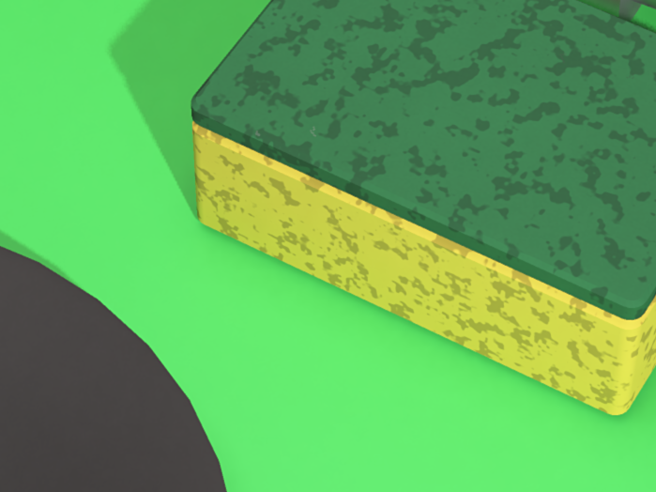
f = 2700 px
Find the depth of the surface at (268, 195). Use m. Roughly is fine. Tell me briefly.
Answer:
Around 0.55 m.
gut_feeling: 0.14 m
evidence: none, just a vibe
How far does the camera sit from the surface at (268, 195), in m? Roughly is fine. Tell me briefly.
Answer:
That's 0.55 m.
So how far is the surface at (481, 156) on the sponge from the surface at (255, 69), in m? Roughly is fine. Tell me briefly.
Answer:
Close to 0.05 m.
